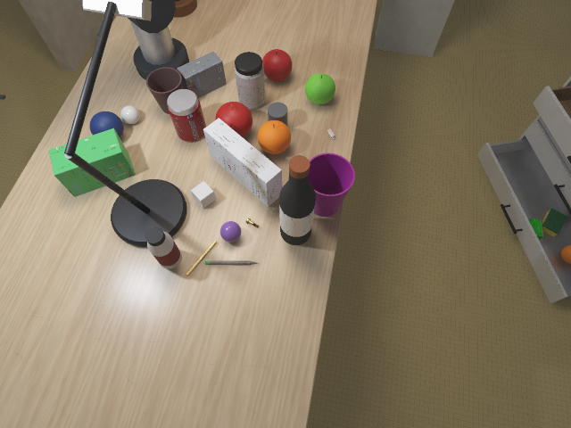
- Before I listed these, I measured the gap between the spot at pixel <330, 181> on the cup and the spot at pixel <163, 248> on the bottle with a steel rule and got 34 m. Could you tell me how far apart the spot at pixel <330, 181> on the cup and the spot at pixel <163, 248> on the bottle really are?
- Roughly 34cm. The 34 m figure must have the wrong number or unit.
